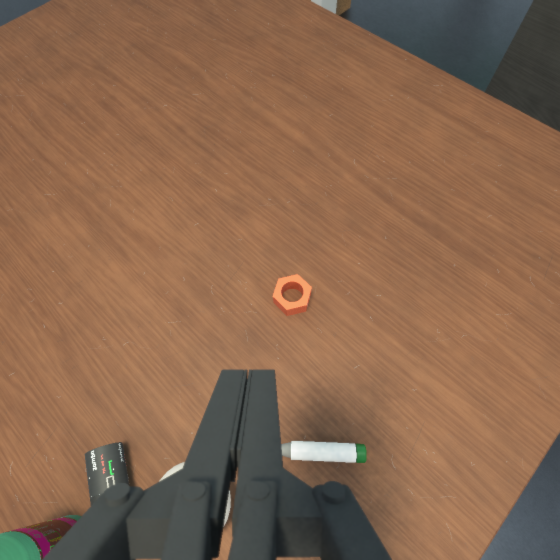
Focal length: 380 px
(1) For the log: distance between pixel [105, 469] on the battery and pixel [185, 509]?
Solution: approximately 32.3 centimetres
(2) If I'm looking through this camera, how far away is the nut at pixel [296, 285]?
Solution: approximately 42.8 centimetres
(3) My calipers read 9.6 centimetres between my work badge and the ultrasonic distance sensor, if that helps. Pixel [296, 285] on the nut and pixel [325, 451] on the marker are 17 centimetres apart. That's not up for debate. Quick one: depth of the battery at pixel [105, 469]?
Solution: approximately 32.8 centimetres
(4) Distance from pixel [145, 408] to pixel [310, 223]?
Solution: approximately 27.8 centimetres
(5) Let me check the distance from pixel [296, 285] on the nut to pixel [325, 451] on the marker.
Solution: 17 centimetres
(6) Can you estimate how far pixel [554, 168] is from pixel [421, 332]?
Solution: approximately 30.2 centimetres
